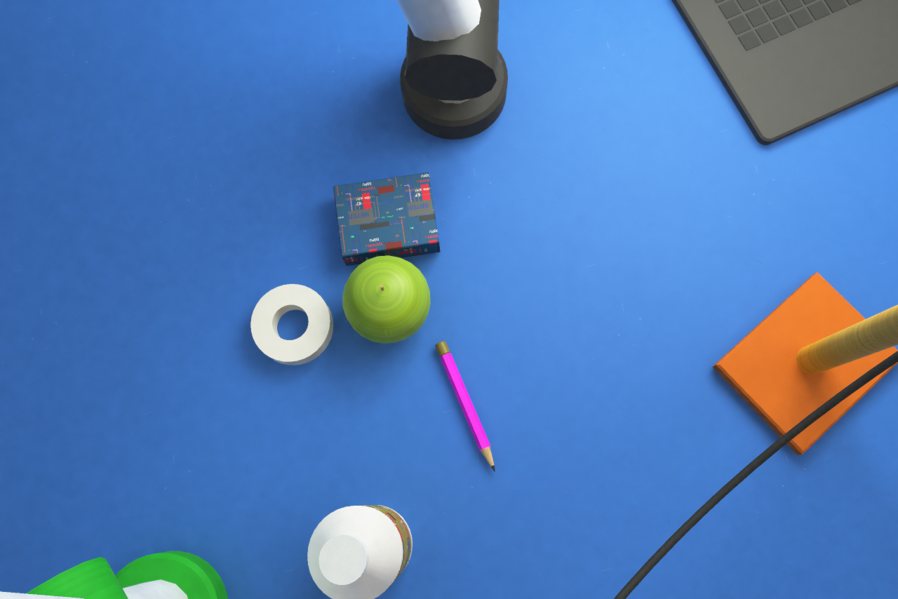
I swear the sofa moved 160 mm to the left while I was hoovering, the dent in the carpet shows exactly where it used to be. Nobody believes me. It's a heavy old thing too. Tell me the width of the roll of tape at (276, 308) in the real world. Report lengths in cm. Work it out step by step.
Distance ≈ 70.5 cm
Edges: (263, 296), (320, 353)
Span in the image = √((320 − 263)² + (353 − 296)²) = 81 px
Focal length ≈ 810 px
Physical span = distance × span in the image ÷ focal length = 70.5 × 81 ÷ 810 = 7.0 cm
